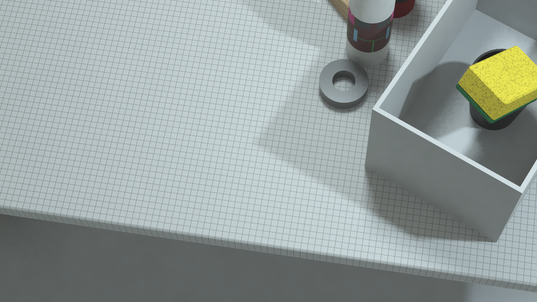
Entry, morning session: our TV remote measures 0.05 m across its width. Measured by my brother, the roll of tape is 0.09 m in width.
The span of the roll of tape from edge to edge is 0.09 m.
